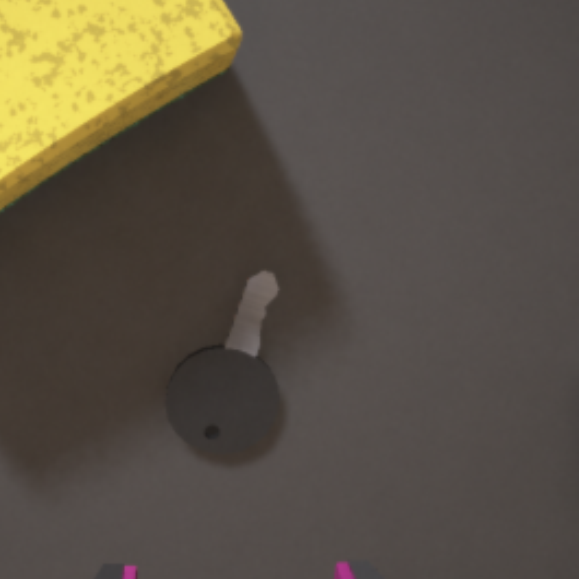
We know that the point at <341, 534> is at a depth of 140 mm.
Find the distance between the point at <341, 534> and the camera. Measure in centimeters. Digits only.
14
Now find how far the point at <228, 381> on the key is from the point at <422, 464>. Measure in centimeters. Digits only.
5.2
